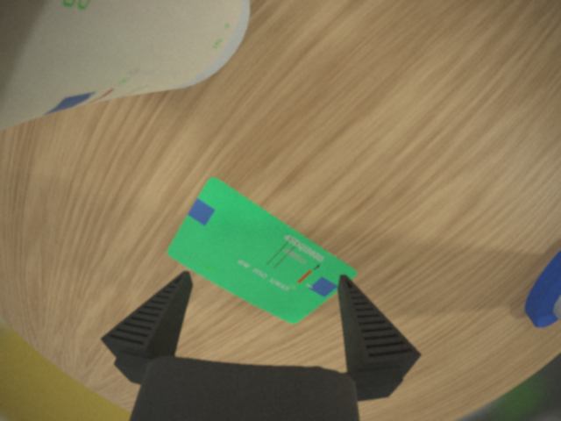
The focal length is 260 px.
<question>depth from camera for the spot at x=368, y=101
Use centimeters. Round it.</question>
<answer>9 cm.</answer>
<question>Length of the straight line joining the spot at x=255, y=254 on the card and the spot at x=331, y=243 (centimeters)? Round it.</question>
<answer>4 cm.</answer>
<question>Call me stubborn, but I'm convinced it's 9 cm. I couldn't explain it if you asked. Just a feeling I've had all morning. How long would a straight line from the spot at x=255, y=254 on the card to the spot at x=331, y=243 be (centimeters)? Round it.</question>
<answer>4 cm.</answer>
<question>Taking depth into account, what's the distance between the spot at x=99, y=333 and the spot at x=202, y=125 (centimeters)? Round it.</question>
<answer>22 cm.</answer>
